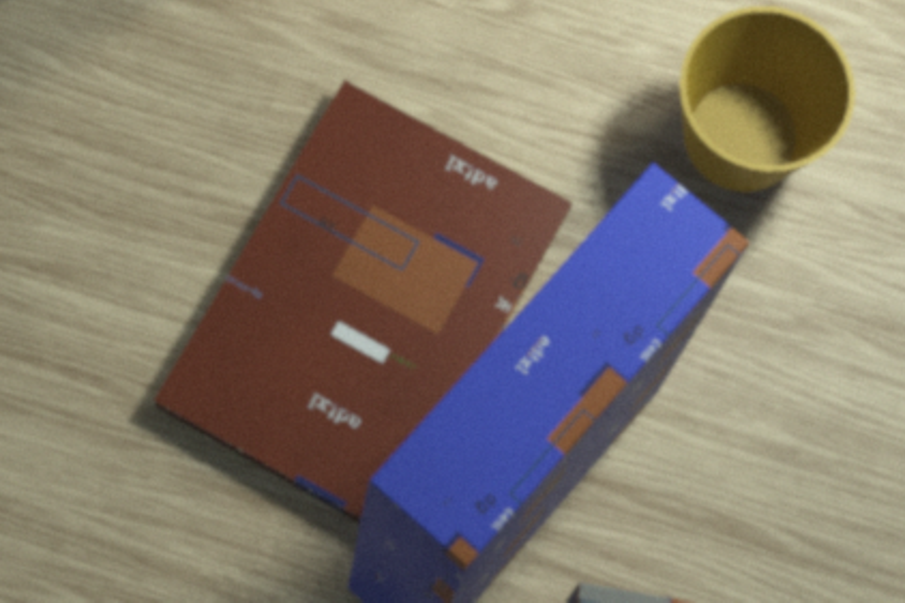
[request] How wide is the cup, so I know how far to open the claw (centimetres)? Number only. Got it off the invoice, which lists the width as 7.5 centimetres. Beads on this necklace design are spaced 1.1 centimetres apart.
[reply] 7.5
